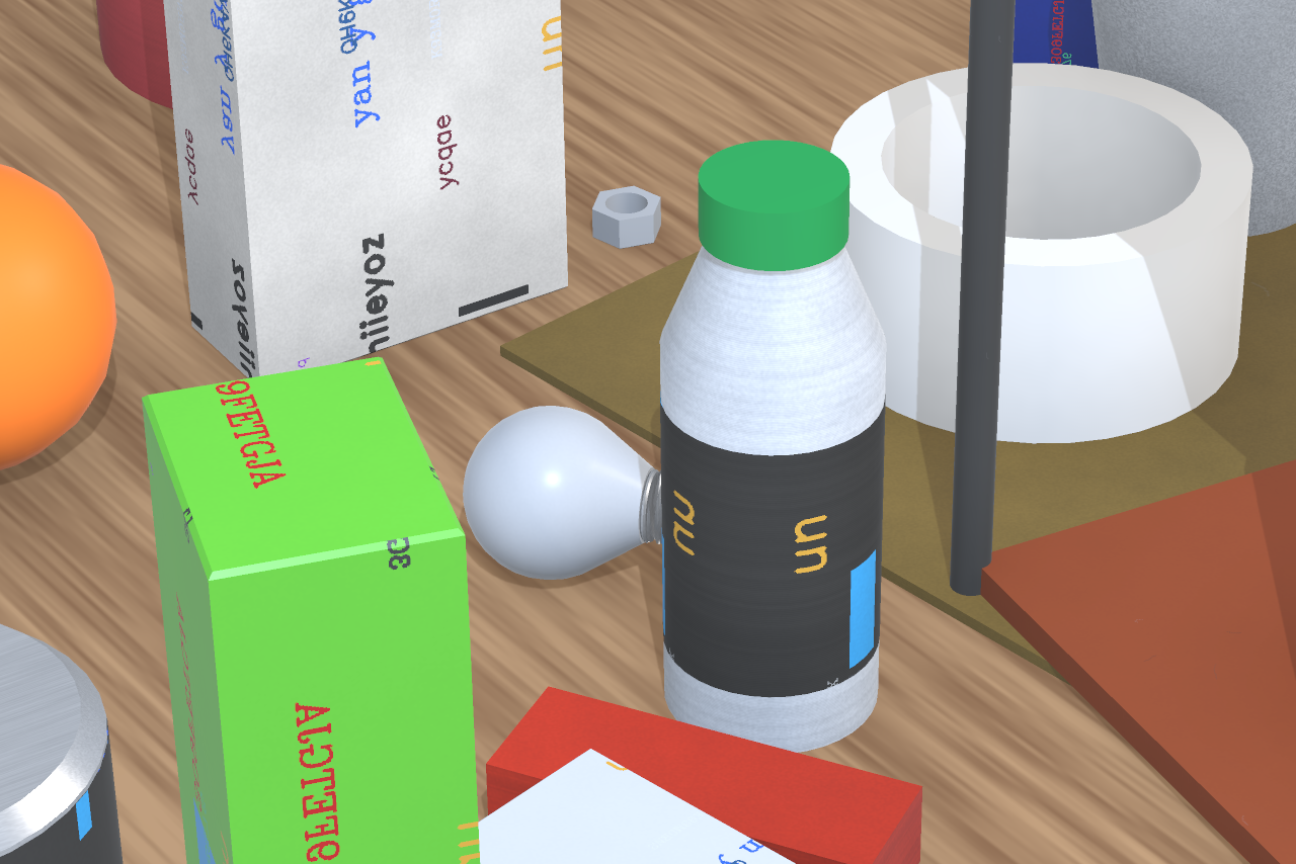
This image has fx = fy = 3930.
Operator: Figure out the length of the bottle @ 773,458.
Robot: Around 5.1 inches.
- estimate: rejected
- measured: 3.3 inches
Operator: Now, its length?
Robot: 3.3 inches.
